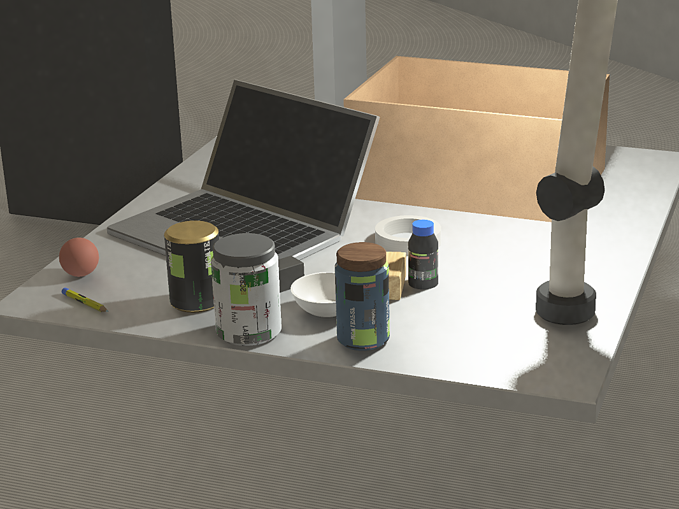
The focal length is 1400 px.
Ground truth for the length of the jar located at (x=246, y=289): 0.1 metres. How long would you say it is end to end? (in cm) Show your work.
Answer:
Physical size: about 10.0 cm (given)
Answer: 10.0 cm
